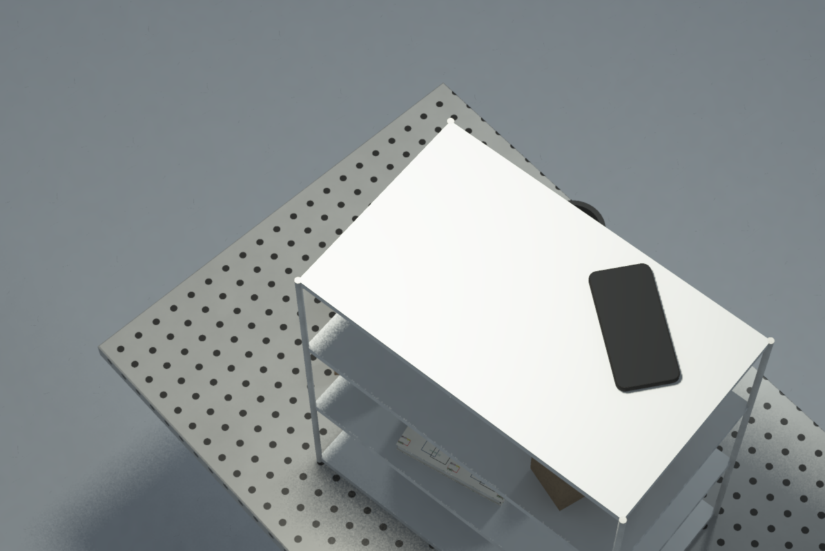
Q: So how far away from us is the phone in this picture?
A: 2.31m.
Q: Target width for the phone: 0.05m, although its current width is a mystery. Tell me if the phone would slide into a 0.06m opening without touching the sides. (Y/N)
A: N.
